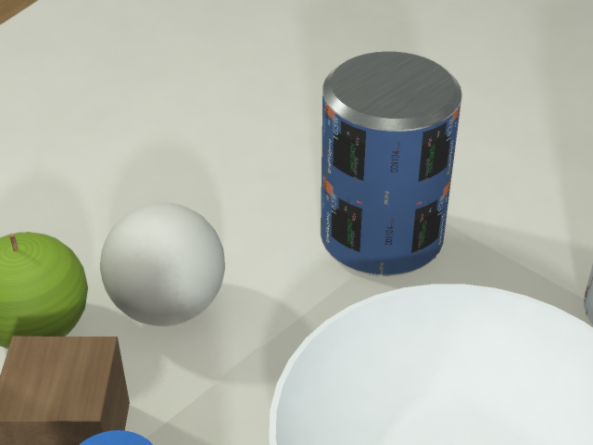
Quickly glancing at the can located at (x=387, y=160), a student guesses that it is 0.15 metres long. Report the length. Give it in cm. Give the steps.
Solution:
Depth ≈ 54.2 cm
Edge pixels: (369, 273), (397, 52)
Span in the image = √((397 − 369)² + (273 − 52)²) = 223 px
Focal length ≈ 960 px
True span = depth × span in the image / focal length = 54.2 × 223 / 960 = 12.6 cm
